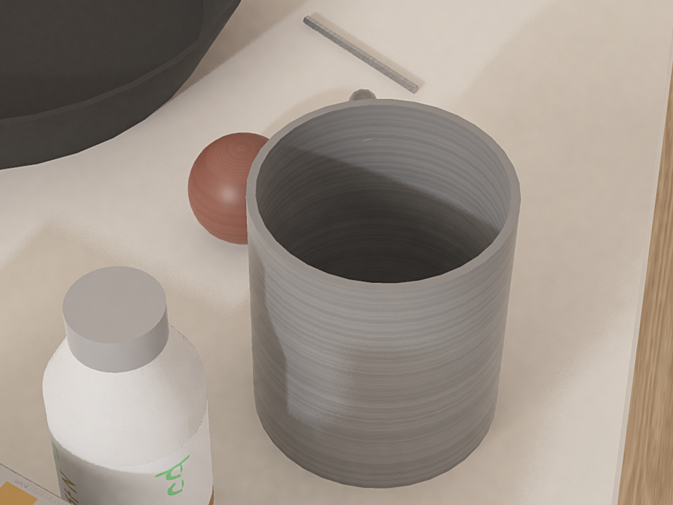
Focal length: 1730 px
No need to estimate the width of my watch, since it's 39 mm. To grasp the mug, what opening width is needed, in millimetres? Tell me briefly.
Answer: Just about 84 mm.
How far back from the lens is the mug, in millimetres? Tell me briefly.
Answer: Approximately 535 mm.
